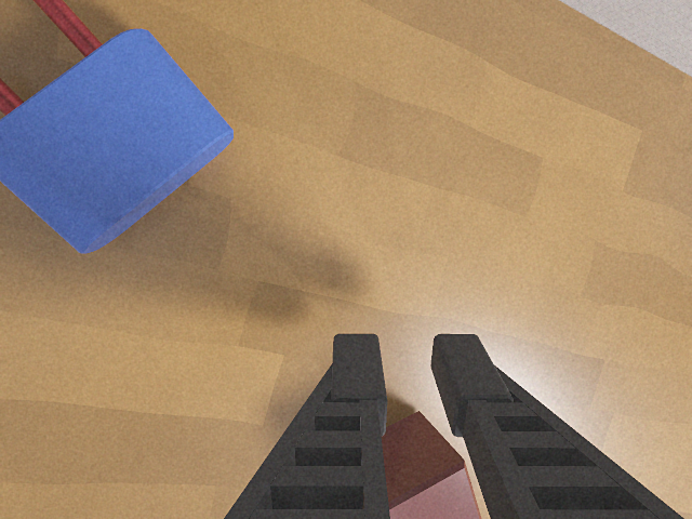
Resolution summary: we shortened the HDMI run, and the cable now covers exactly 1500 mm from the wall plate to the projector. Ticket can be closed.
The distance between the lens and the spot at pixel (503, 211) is 119 mm.
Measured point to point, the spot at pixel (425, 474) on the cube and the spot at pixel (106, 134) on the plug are 104 mm apart.
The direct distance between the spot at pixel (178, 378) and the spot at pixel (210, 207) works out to 45 mm.
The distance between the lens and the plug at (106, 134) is 71 mm.
